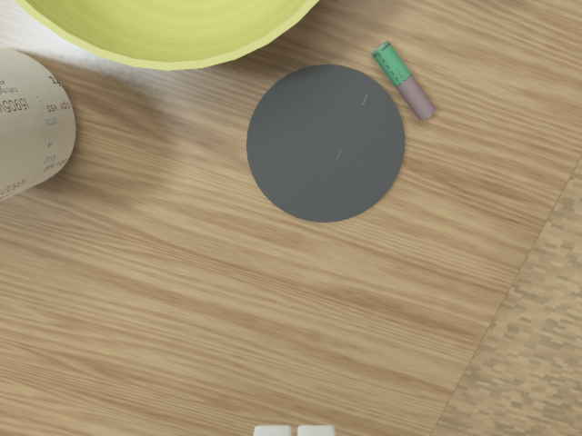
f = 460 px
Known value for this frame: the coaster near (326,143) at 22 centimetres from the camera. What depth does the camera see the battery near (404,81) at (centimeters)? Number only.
20.5
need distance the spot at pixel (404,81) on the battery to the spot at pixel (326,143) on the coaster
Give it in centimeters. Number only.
4.5
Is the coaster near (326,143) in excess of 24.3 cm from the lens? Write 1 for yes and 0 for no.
0
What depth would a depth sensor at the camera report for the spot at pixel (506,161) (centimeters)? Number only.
22.5
